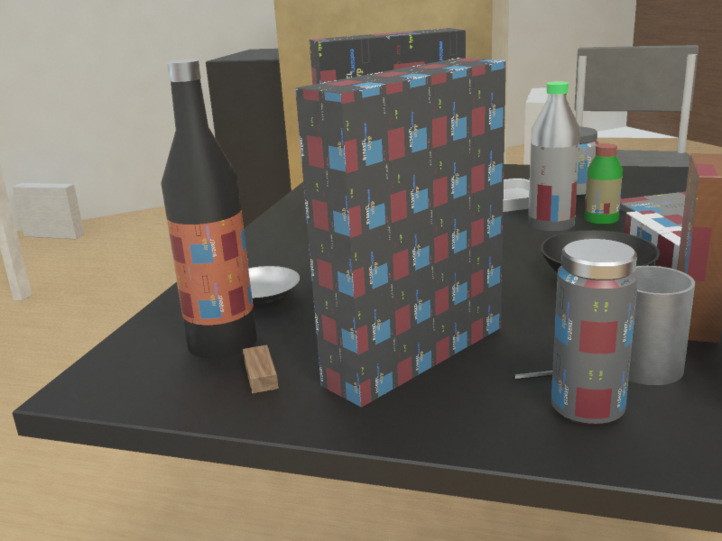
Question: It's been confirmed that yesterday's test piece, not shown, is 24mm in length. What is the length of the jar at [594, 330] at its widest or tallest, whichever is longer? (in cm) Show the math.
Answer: Distance from the camera ≈ 61.6 cm
Edges: (590, 425), (599, 239)
Apparent size = √((599 - 590)² + (425 - 239)²) = 186 px
Focal length ≈ 740 px
True size = distance from the camera · apparent size / focal length = 61.6 · 186 / 740 = 15.5 cm
